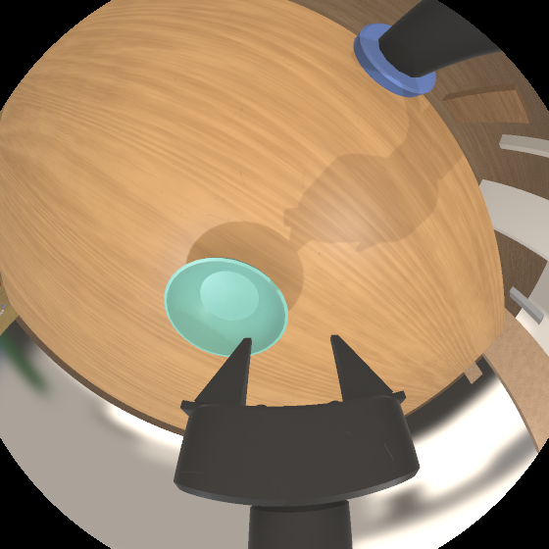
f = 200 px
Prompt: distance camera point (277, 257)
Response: 19.3 centimetres

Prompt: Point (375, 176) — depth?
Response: 15.5 centimetres

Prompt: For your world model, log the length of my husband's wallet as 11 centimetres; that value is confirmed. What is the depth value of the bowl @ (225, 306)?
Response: 21.6 centimetres

